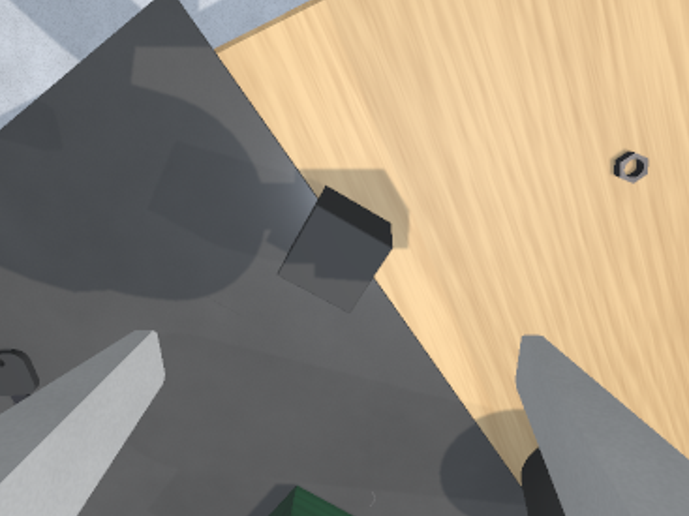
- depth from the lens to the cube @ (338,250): 15.4 cm.
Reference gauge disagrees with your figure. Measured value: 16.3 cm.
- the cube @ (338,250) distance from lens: 16.3 cm.
